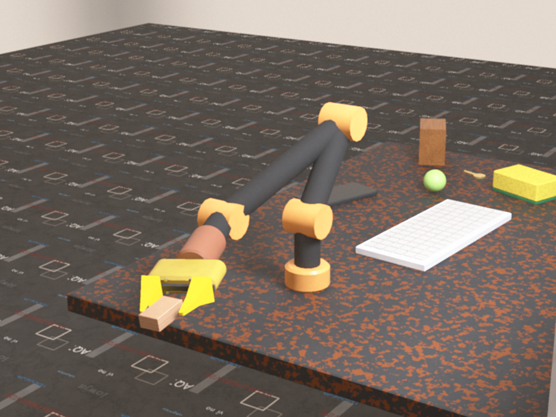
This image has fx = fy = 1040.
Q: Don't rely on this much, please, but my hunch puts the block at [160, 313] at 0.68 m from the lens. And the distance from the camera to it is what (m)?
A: approx. 1.28 m
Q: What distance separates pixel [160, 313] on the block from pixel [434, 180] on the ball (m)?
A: approx. 0.85 m
